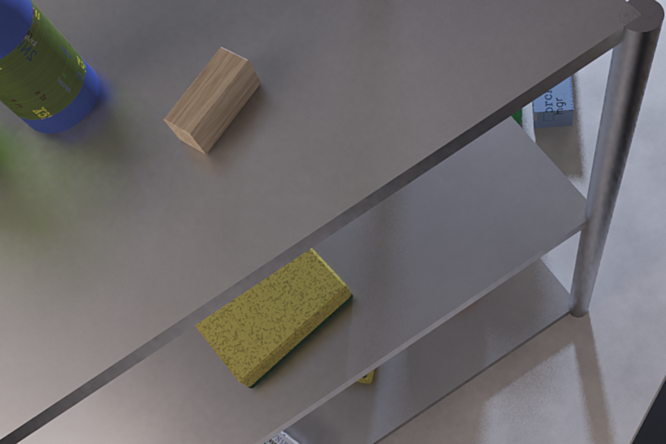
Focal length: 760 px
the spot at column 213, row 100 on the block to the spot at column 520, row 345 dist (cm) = 52.2
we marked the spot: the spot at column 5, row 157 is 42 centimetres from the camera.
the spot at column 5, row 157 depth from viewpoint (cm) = 42
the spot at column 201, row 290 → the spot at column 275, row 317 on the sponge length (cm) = 21.7
